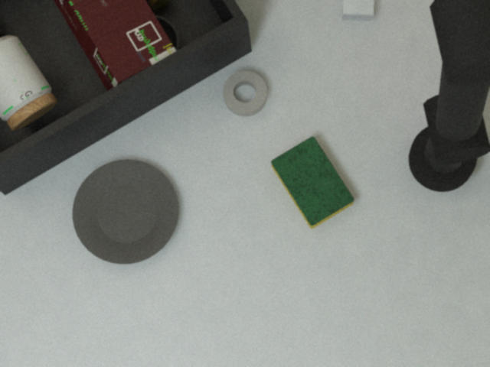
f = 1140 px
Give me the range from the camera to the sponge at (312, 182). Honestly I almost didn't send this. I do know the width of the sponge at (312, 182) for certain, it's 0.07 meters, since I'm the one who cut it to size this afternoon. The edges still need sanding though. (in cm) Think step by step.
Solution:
True size ~ 7.0 cm, as given
Endpoints: (290, 195), (334, 168)
Apparent size = sqrt((334 - 290)**2 + (195 - 168)**2) = 52 px
Depth = focal length * true size / apparent size = 1140 * 7.0 / 52 = 153.5 cm
